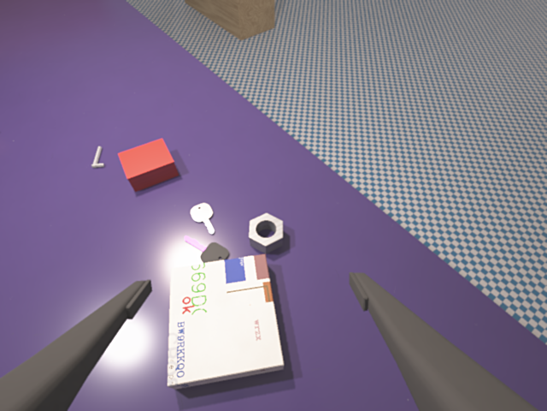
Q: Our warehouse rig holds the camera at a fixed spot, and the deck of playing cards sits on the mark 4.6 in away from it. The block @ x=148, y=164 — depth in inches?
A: The depth is 16.3 in.
